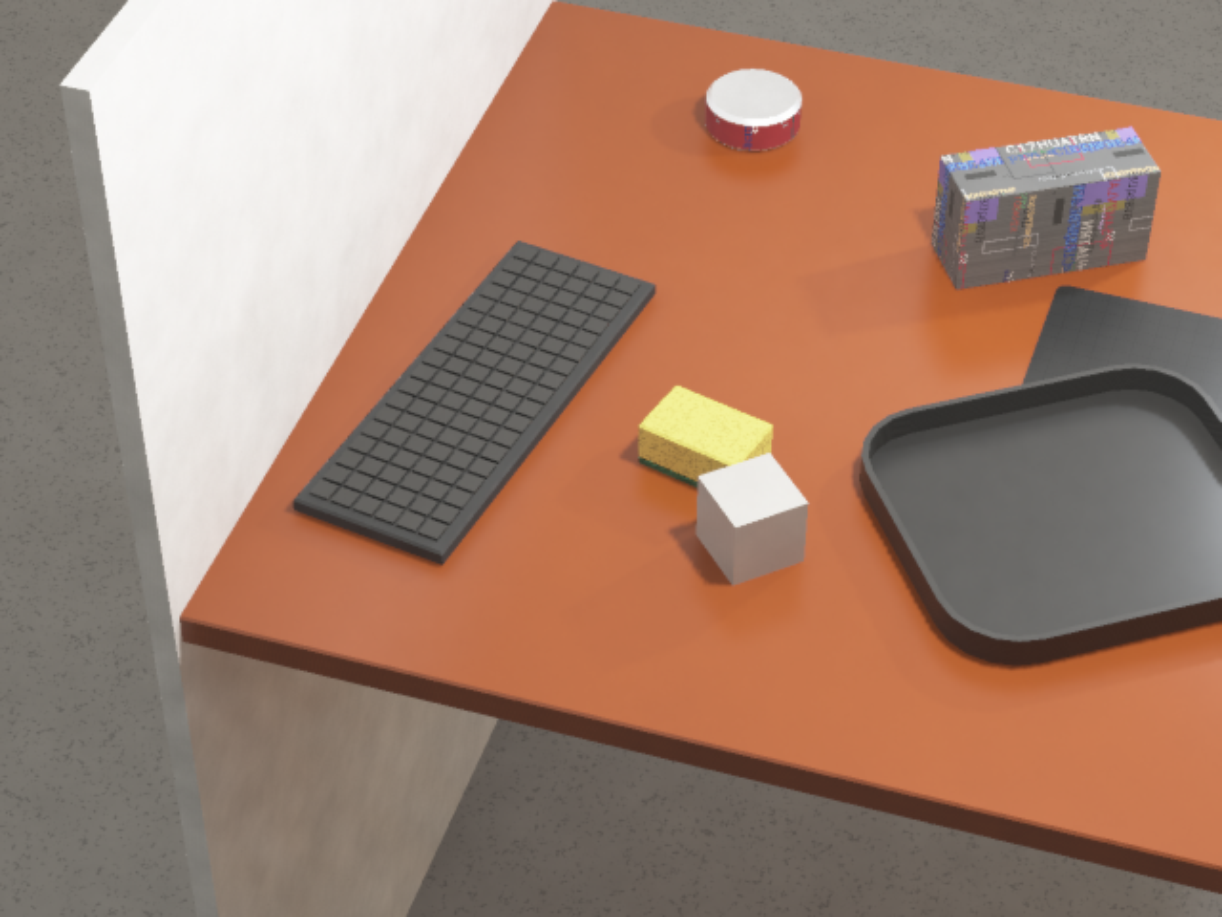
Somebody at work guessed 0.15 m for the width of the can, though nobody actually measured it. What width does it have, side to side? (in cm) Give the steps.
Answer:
Distance ≈ 237.5 cm
Opposite edges: (707, 109), (800, 109)
Span in pixels = 800 − 707 = 93 px
Focal length ≈ 2690 px
Real span = distance × span in pixels / focal length = 237.5 × 93 / 2690 = 8.2 cm
